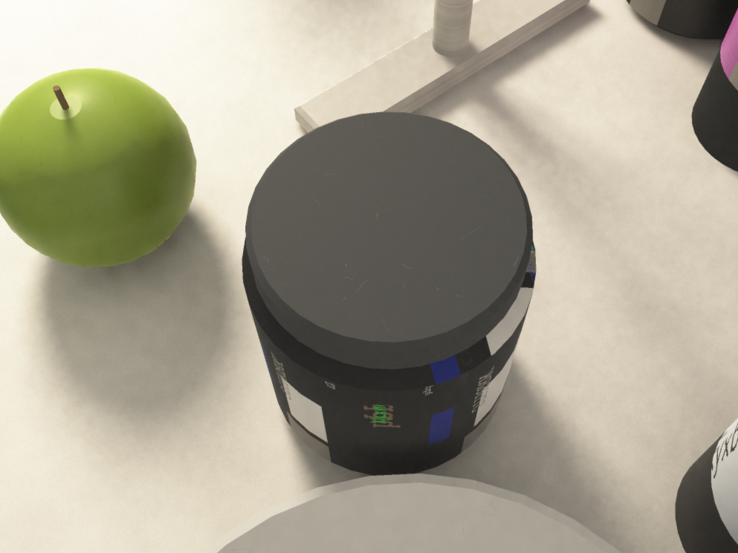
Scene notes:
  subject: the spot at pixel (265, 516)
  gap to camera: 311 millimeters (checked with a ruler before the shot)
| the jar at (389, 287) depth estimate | 269 millimeters |
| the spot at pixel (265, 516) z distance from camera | 311 millimeters |
